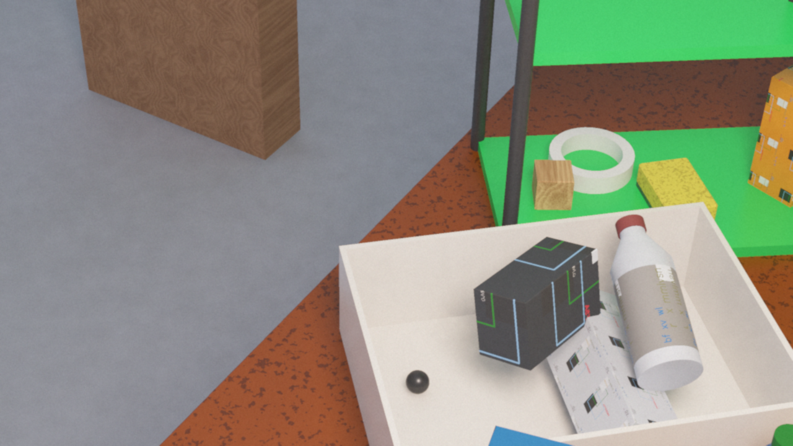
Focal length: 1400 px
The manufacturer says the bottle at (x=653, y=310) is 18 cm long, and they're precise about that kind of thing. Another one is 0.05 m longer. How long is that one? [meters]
0.23
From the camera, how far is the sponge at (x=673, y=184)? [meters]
1.62
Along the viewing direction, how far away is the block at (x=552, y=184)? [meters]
1.61
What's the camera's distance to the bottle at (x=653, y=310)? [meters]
1.32
